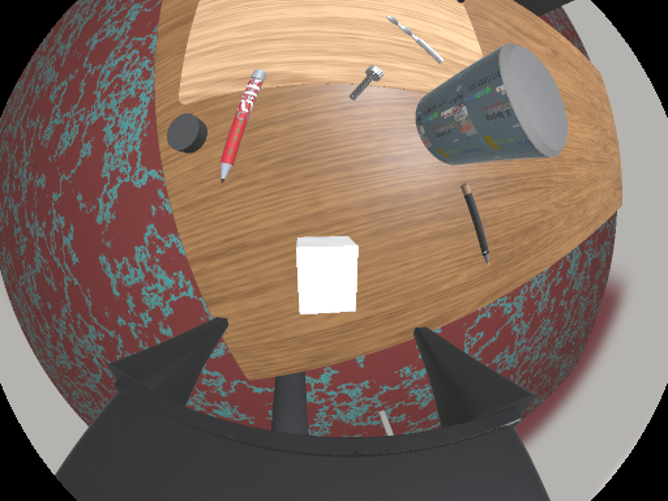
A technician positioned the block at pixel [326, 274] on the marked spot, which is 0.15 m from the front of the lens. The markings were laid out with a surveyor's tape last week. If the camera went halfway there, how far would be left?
0.075 m
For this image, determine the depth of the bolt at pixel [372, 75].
0.142 m
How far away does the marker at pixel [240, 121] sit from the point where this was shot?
0.138 m
